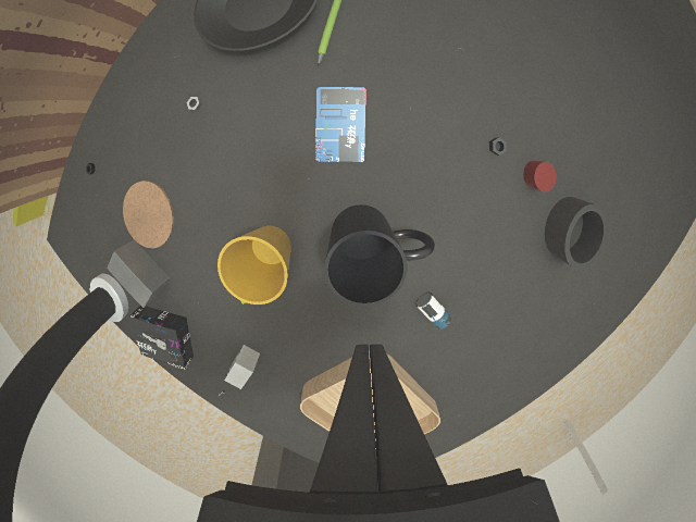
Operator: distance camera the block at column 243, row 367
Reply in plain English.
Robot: About 361 millimetres from the camera.
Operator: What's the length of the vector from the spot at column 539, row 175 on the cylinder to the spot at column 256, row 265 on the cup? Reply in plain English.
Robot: roughly 368 millimetres
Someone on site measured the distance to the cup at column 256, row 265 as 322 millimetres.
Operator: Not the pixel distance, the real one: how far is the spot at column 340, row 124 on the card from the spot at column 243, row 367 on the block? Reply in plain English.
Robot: It comes to 341 millimetres.
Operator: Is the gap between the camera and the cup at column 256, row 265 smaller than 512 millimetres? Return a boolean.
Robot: True
